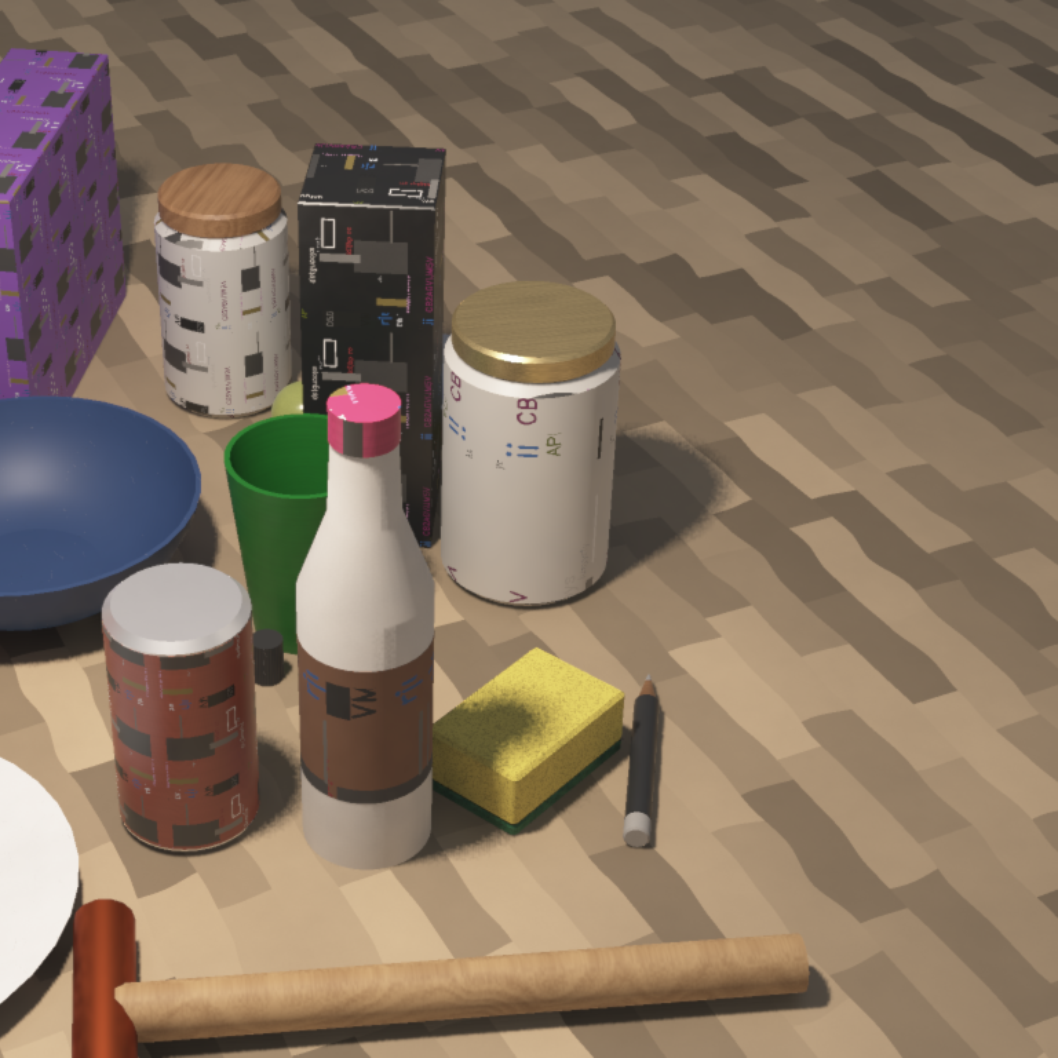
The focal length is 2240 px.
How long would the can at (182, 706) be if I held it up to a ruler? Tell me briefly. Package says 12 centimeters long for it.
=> You said it's 12 centimeters.
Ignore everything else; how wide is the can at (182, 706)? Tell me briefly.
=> 6 centimeters
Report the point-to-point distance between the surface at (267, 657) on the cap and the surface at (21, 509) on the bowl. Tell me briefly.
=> Straight line: 19 centimeters.
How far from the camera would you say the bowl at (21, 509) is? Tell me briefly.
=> The camera is 113 centimeters from the bowl at (21, 509).
